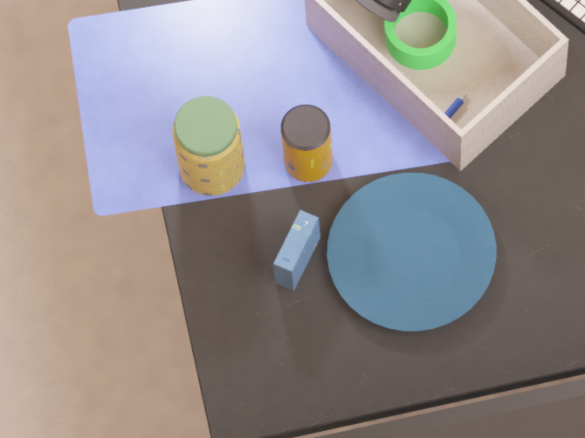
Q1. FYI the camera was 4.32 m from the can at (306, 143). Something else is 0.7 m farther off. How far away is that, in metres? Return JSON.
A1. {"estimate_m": 5.02}

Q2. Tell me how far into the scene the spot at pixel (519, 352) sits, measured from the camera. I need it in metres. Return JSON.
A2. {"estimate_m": 4.33}

